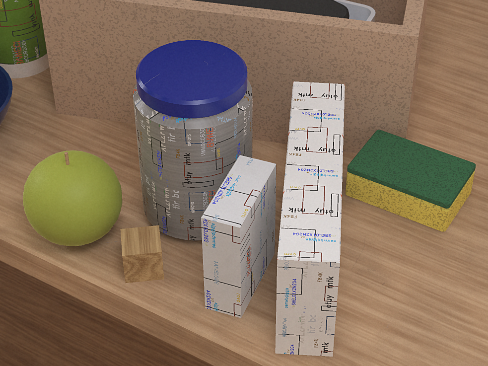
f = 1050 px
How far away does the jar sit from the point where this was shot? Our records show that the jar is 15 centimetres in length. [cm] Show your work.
Physical size = 15.0 cm (as stated)
Edge pixels: (192, 40), (192, 240)
Apparent size = 240 − 40 = 200 px
Depth = focal length × physical size ÷ apparent size = 1050 × 15.0 ÷ 200 = 78.8 cm
